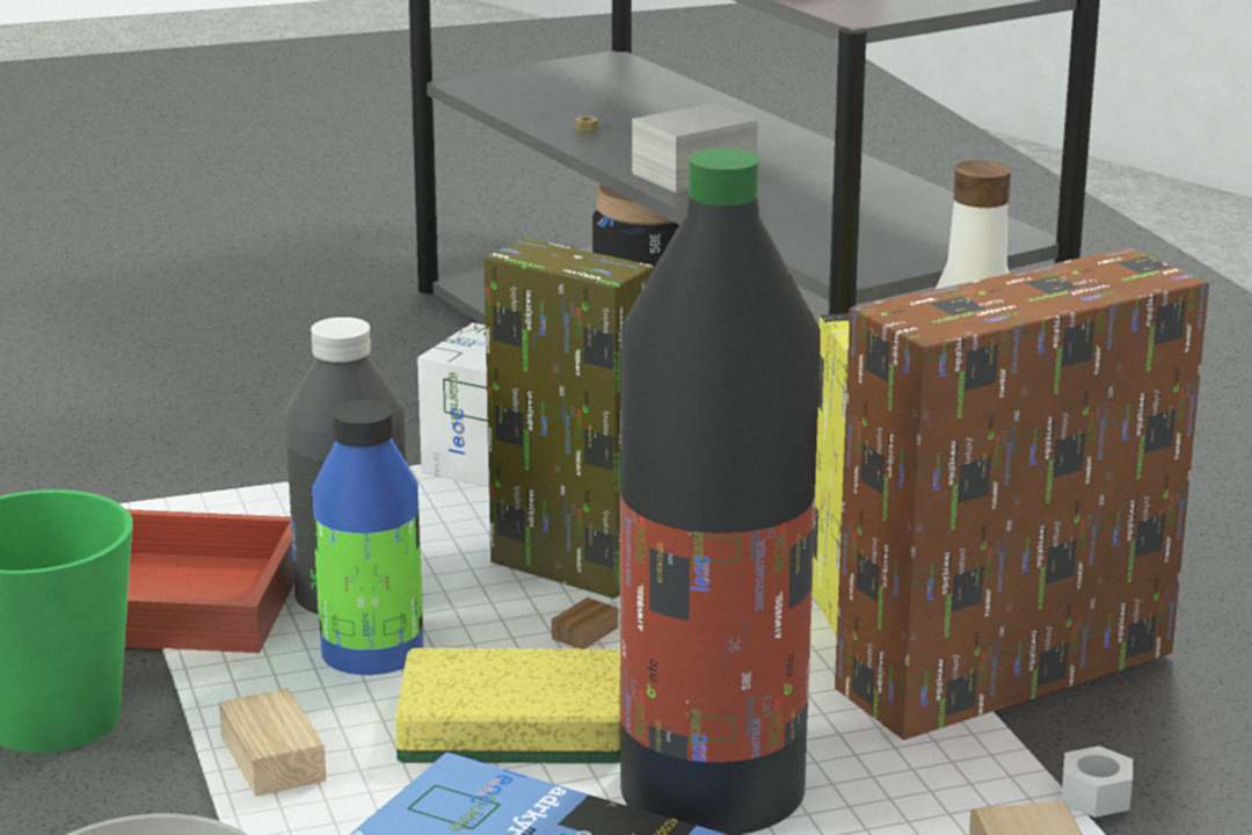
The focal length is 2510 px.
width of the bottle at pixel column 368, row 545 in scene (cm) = 5.2
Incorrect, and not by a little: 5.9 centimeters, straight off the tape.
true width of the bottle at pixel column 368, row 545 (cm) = 5.9
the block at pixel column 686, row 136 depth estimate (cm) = 171.4
